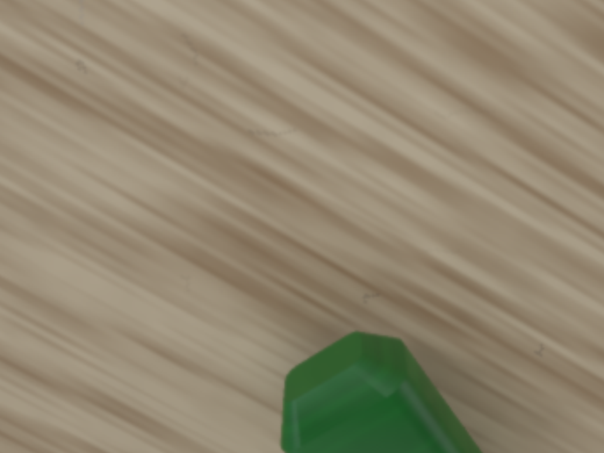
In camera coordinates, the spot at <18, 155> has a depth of 0.142 m.
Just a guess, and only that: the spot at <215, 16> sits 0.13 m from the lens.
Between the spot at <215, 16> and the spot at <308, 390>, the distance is 0.062 m.
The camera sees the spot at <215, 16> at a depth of 0.134 m.
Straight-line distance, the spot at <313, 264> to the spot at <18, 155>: 0.053 m.
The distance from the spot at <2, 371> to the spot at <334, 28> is 0.086 m.
